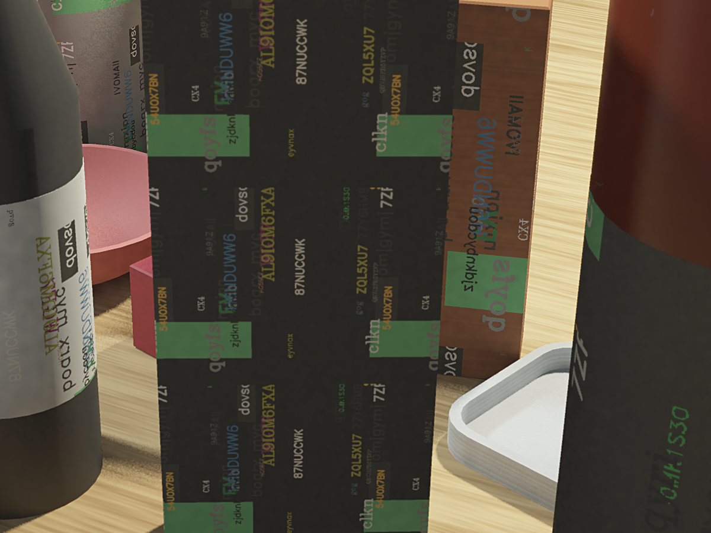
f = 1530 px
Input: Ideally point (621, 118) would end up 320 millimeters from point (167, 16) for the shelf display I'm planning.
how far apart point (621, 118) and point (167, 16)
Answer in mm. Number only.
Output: 107
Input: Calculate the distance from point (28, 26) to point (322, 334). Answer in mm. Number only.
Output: 134
